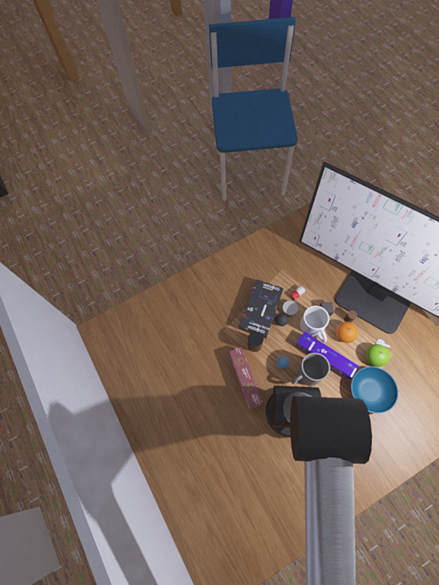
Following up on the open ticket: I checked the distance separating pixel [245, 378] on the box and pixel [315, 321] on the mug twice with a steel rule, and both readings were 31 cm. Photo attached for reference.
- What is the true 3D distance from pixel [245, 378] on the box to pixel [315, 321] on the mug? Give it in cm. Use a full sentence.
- Measured point to point, pixel [245, 378] on the box and pixel [315, 321] on the mug are 31 cm apart.
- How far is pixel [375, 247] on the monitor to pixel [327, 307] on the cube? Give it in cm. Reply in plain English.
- Straight-line distance, pixel [375, 247] on the monitor to pixel [327, 307] on the cube: 27.2 cm.
